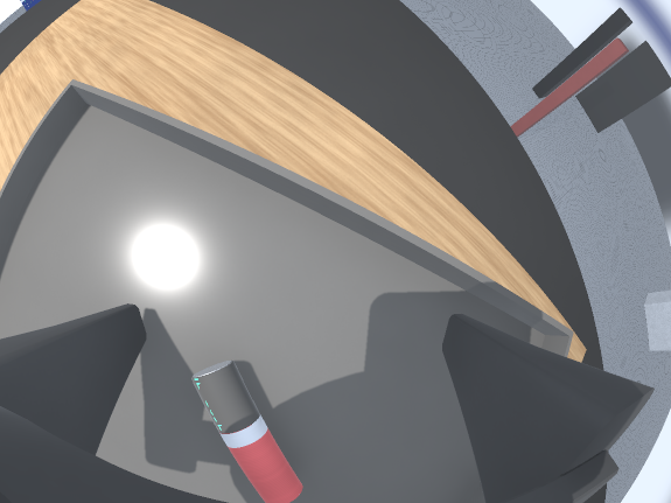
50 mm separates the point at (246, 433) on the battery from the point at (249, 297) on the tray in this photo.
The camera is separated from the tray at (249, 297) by 102 mm.
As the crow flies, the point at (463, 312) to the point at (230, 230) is 105 mm.
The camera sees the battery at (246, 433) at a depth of 78 mm.
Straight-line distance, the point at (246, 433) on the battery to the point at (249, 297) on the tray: 50 mm.
